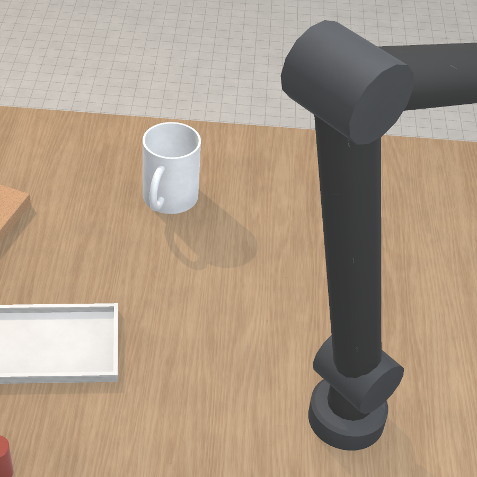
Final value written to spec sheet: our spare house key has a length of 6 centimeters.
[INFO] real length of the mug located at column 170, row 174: 12.5 centimeters
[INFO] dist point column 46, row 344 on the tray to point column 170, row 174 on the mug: 28.7 centimeters
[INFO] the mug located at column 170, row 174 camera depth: 131.5 centimeters
